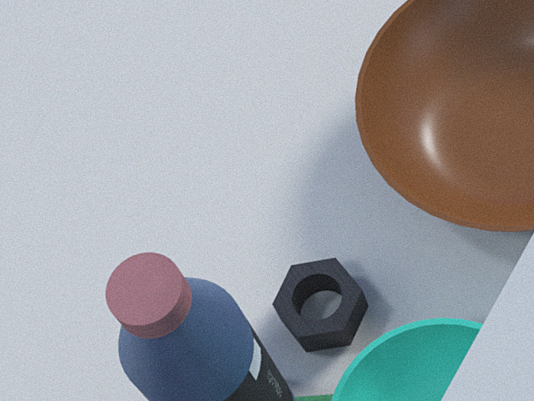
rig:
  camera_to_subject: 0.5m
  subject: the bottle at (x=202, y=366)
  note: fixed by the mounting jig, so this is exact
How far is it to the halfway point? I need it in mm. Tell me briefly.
Going by the figure you gave, it's 250mm.
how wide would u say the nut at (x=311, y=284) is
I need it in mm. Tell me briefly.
38mm
